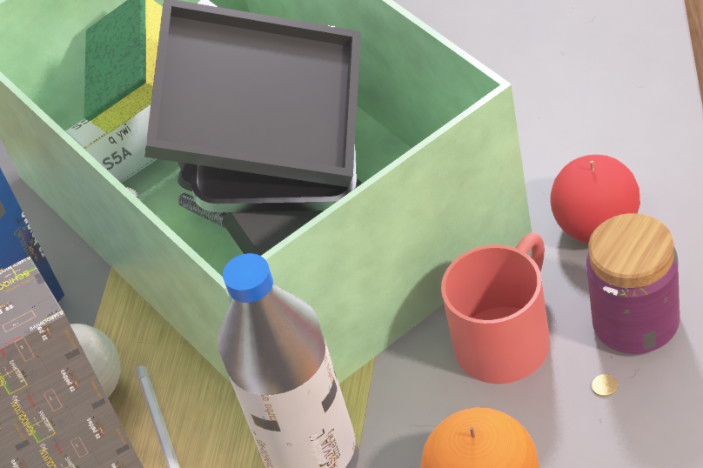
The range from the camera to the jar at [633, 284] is 46 inches.
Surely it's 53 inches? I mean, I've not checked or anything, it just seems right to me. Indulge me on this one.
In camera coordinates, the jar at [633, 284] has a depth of 46 inches.
